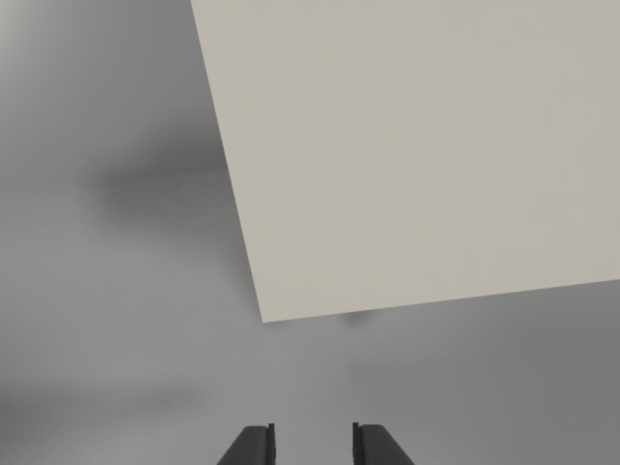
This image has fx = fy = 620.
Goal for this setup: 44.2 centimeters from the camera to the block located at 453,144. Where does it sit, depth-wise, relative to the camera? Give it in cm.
Roughly 4 centimeters from the viewpoint.
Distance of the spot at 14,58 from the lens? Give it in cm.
Its depth is about 7.3 centimeters.
